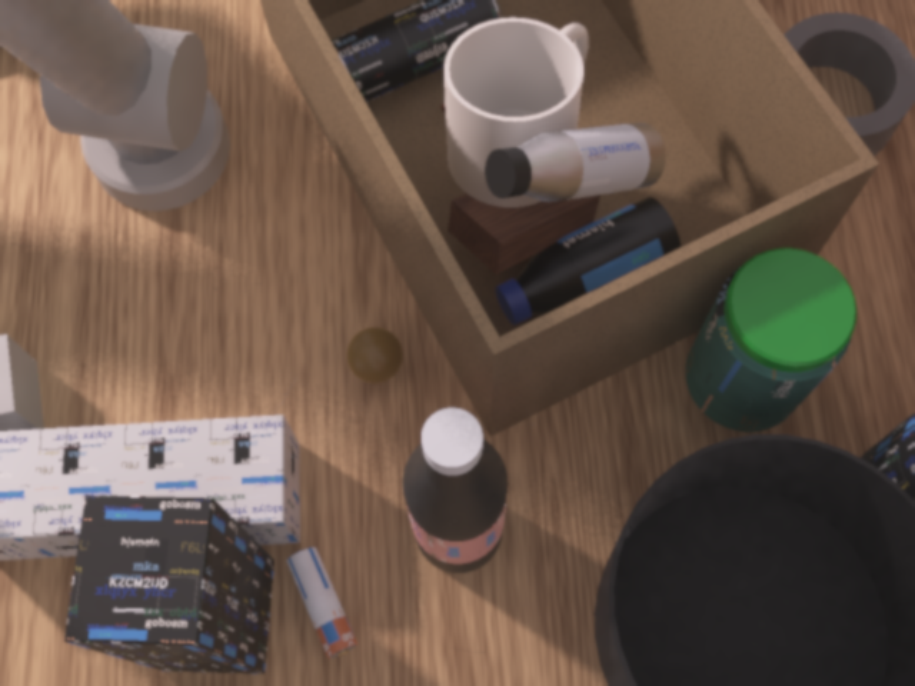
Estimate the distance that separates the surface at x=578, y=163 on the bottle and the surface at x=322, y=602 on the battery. 32.5 cm
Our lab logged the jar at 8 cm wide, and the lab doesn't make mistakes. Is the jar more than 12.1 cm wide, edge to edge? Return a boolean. false
